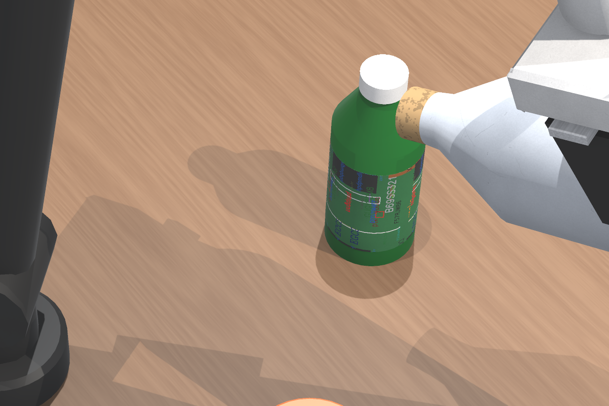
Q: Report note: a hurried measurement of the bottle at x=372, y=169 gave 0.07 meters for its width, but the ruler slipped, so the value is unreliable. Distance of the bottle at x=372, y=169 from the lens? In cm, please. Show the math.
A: Physical size ≈ 6.0 cm
Opposite edges: (329, 156), (423, 163)
Size in the image = √((423 - 329)² + (163 - 156)²) = 94 px
Focal length ≈ 1990 px
Distance from the camera = focal length × physical size / size in the image = 1990 × 6.0 / 94 = 127.0 cm
